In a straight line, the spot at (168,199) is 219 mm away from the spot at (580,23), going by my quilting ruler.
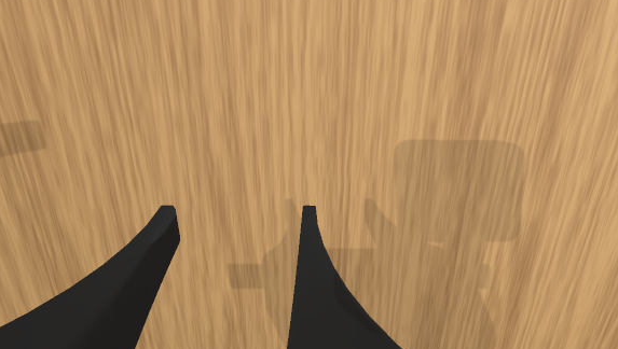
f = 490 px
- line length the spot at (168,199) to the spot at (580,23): 219 mm
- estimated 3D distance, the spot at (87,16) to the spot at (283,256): 156 mm
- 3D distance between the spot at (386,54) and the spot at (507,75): 58 mm
